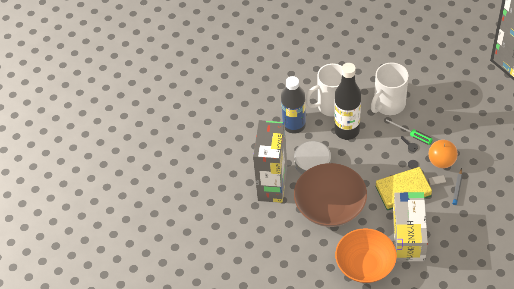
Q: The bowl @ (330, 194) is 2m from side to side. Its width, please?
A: That 2m doesn't fit this picture. I'd estimate 0.15m.
